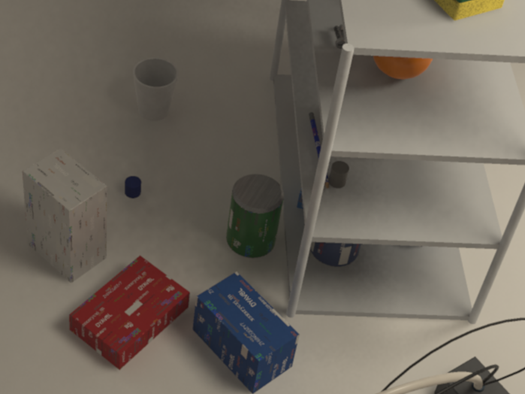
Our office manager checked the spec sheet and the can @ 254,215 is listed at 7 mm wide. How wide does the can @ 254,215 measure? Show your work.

7 mm can't be right, so I'll go by the picture.
Depth ≈ 153.7 cm
Endpoints: (229, 212), (278, 219)
Apparent span = √((278 - 229)² + (219 - 212)²) = 49 px
Focal length ≈ 1080 px
Real span = depth · apparent span / focal length = 153.7 · 49 / 1080 = 7.0 cm
